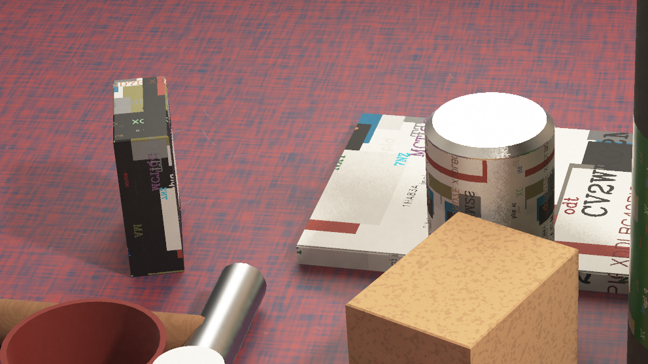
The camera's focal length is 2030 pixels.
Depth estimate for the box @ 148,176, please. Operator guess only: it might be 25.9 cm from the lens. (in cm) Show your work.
Real size ≈ 3.2 cm
Edges: (118, 179), (176, 173)
Apparent size = √((176 - 118)² + (179 - 173)²) = 58 px
Depth = focal length × real size / apparent size = 2030 × 3.2 / 58 = 112.0 cm
